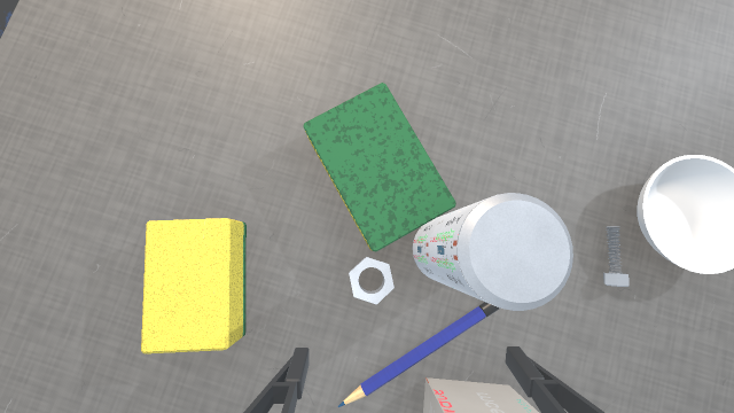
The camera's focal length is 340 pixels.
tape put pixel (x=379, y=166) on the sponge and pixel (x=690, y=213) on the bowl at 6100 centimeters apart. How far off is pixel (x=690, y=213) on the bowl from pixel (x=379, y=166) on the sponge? Roughly 27.2 centimeters. The 6100 centimeters figure must have the wrong number or unit.
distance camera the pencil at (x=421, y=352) Around 26.1 centimeters
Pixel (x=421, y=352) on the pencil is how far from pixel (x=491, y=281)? Around 14.1 centimeters
